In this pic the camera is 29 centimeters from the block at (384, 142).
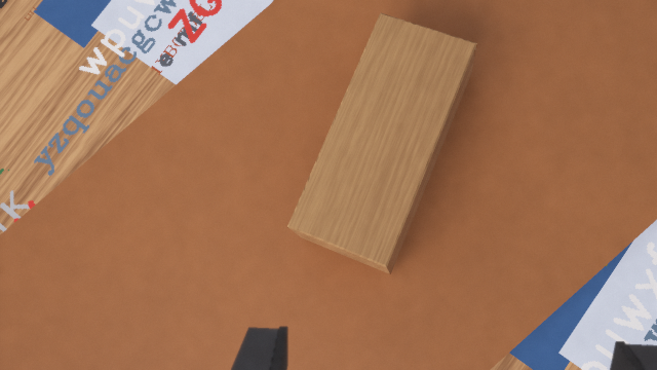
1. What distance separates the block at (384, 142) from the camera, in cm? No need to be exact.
29 centimeters
